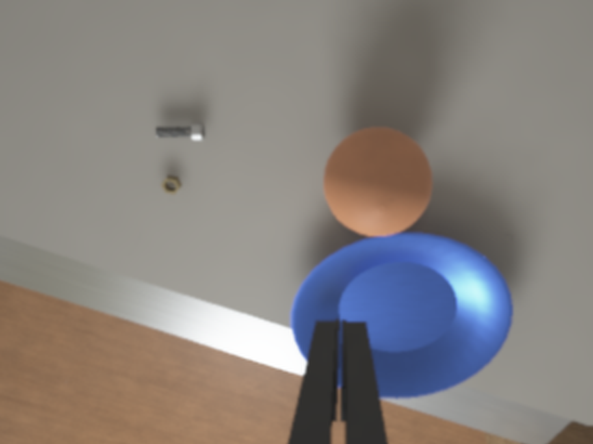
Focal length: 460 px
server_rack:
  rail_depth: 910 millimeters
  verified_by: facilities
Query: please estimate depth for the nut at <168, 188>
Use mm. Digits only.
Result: 281
